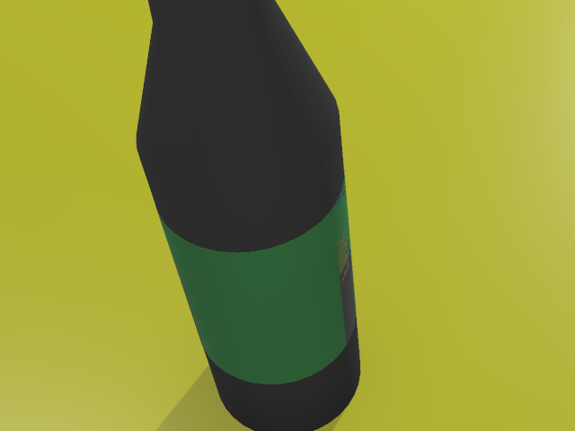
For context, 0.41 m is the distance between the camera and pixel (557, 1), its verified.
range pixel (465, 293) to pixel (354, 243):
0.046 m
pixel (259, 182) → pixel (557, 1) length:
0.275 m
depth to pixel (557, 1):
0.41 m
